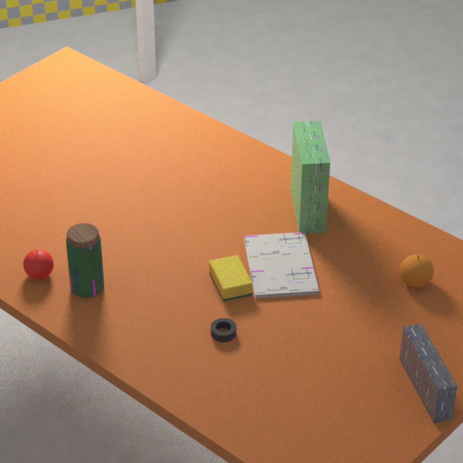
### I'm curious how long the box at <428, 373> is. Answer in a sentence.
The span of the box at <428, 373> along its longest direction is 0.7 feet.

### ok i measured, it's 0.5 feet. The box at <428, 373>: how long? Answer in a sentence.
The true length of the box at <428, 373>, not its pixel size, is 0.5 feet.

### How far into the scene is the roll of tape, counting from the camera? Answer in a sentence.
The distance between the lens and the roll of tape is 6.9 feet.

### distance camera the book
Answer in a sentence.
The camera depth at the book is 7.2 feet.

